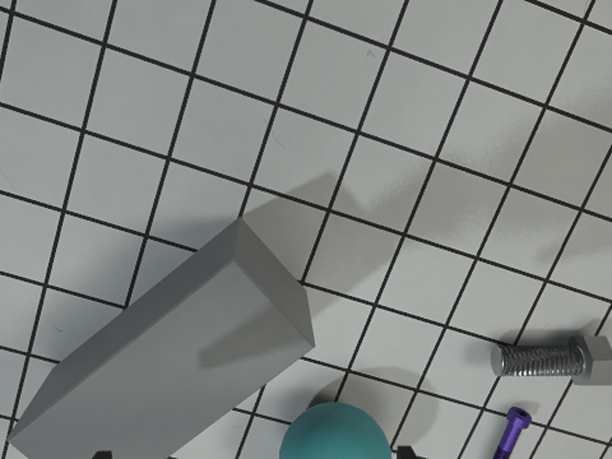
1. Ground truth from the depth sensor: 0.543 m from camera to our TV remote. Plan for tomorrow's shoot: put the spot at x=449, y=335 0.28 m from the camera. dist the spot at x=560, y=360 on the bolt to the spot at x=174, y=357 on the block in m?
0.145
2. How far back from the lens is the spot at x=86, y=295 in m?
0.224
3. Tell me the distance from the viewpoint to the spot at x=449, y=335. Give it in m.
0.239
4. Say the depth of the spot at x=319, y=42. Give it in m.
0.202
